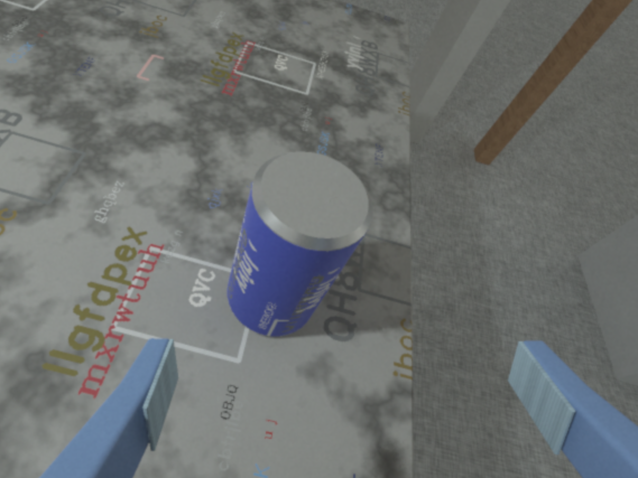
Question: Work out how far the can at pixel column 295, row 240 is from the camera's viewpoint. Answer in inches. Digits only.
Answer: 7.9

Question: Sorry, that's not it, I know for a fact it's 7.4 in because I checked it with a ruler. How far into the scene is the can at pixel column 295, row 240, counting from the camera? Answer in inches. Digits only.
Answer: 7.4

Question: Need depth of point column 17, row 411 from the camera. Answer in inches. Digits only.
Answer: 8.4

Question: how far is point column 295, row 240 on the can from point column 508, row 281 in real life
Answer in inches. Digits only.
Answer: 44.4

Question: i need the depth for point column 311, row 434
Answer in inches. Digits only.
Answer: 9.9

